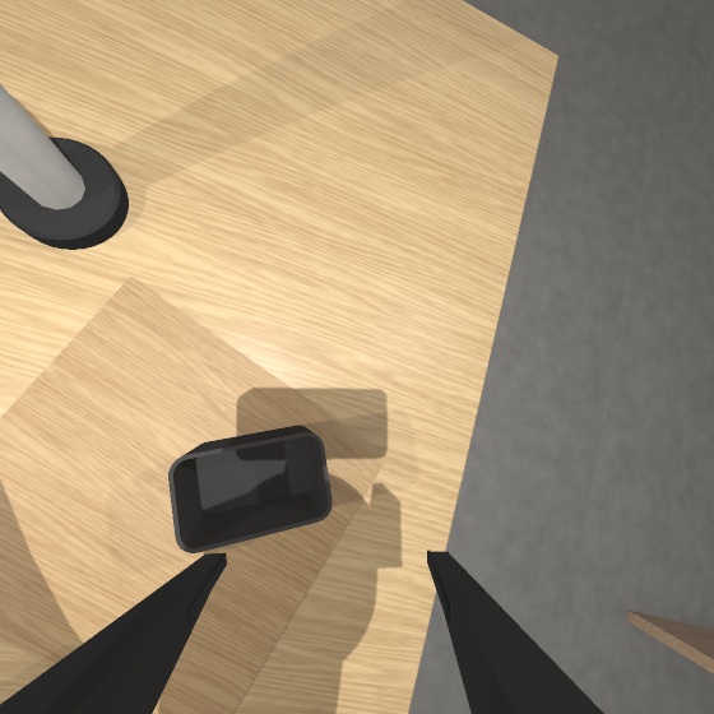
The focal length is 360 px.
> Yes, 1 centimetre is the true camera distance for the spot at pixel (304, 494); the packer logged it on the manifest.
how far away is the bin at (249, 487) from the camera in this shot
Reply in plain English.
I'd say 31.7 centimetres.
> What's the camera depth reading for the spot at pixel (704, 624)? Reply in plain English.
Approximately 123.8 centimetres.
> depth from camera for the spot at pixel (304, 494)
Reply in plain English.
That 1 centimetre doesn't fit this picture. I'd estimate 32.3 centimetres.
